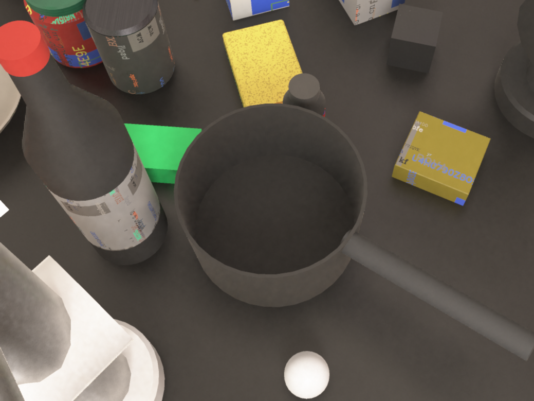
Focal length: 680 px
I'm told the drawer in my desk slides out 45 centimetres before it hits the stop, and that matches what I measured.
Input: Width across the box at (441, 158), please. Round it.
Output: about 8 centimetres
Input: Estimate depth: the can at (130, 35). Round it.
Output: about 66 centimetres
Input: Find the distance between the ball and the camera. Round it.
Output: about 58 centimetres
